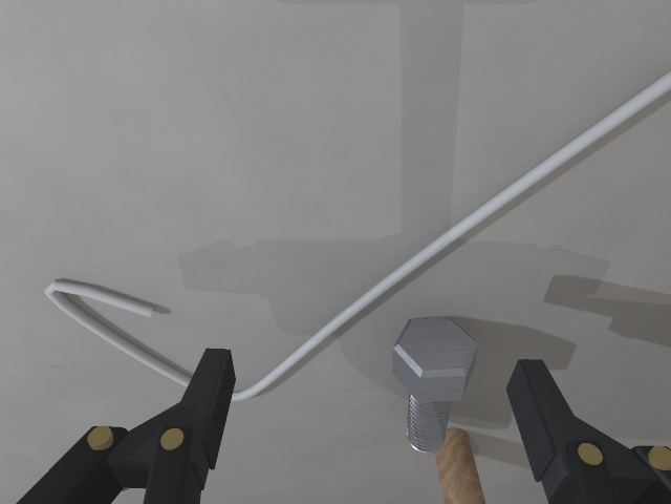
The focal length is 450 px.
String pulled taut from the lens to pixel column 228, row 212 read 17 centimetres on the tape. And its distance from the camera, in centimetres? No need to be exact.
17
